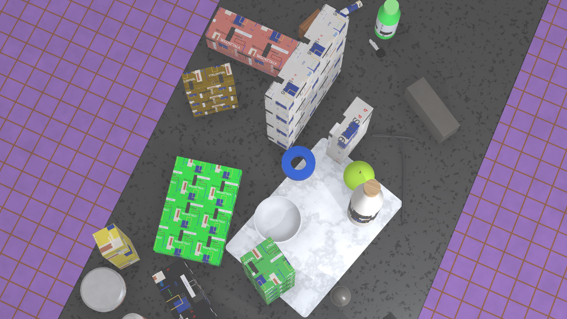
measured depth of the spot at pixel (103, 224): 2.6 m
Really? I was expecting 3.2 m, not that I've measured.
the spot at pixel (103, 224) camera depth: 2.6 m
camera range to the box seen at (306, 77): 1.6 m
